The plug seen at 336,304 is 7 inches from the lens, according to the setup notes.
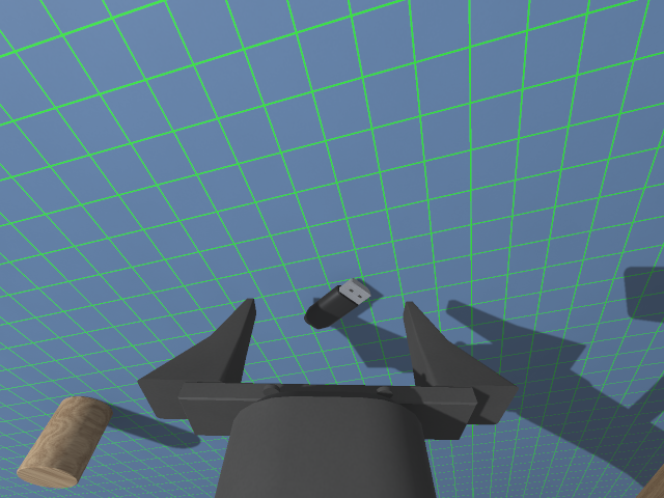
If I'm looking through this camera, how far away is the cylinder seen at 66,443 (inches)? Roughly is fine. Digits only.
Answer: 9
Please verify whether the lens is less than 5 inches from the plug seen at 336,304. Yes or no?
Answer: No
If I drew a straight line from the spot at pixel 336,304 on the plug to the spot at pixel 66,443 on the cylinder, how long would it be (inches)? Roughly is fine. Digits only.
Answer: 8
